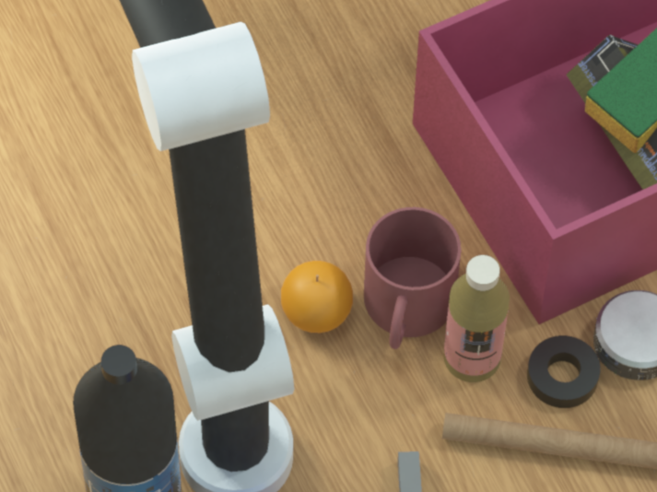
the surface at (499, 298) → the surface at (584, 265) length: 0.12m
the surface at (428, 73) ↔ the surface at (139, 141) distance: 0.32m
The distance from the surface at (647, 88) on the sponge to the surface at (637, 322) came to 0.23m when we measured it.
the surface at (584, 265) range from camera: 2.68m
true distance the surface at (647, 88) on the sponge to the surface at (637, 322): 0.23m
